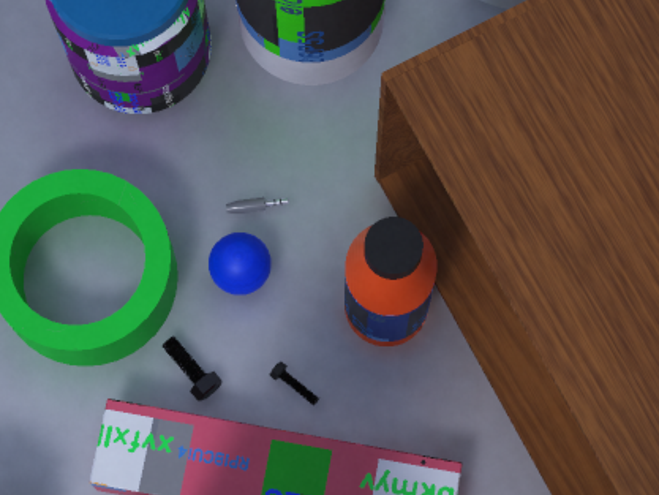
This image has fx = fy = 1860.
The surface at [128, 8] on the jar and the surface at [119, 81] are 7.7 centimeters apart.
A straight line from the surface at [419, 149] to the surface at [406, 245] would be 17.3 centimeters long.
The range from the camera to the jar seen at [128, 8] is 118.5 centimeters.
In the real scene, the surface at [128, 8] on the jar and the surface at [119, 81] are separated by 7.7 centimeters, point to point.
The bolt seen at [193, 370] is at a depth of 126.5 centimeters.
